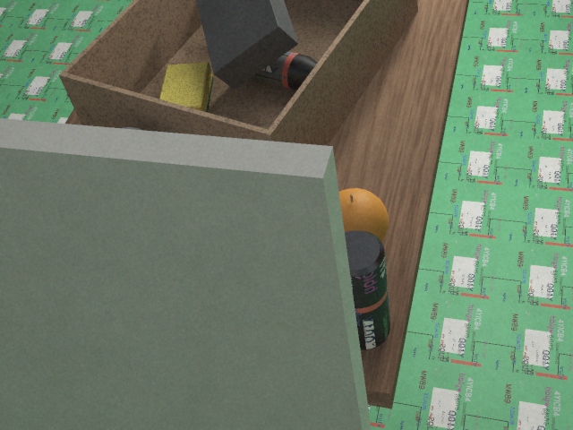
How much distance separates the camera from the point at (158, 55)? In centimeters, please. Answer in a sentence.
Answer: That's 112 centimetres.
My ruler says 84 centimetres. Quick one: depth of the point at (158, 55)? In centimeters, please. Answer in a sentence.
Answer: It's 84 centimetres away.
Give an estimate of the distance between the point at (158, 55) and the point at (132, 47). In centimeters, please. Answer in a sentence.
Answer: I get 5 centimetres.
